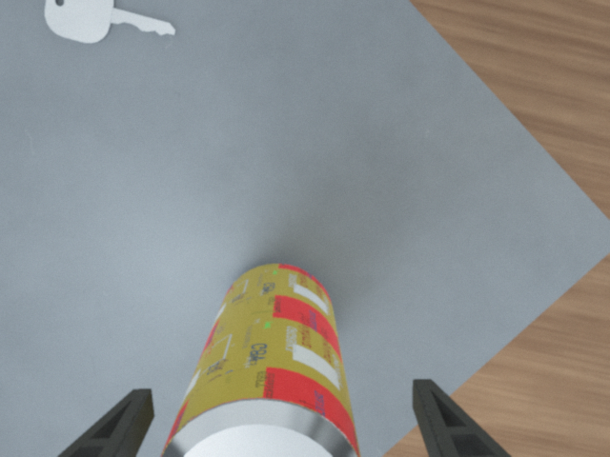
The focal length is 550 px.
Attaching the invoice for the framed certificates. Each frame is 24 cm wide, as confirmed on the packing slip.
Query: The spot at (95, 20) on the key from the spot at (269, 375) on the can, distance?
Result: 17.4 cm
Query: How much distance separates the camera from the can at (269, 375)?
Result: 14.3 cm
